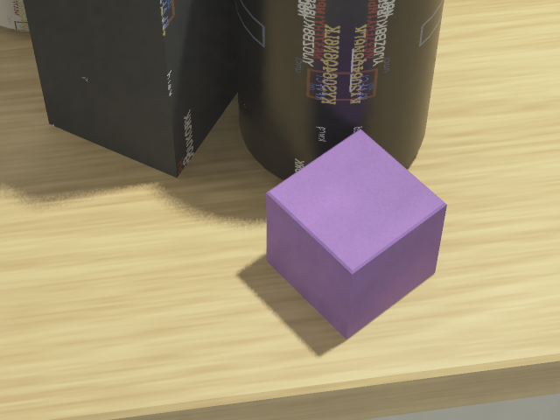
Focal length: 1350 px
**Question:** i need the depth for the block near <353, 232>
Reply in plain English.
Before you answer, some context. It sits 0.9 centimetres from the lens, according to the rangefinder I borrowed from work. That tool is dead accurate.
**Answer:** Roughly 46.6 centimetres. The 0.9 centimetres figure must have the wrong number or unit.

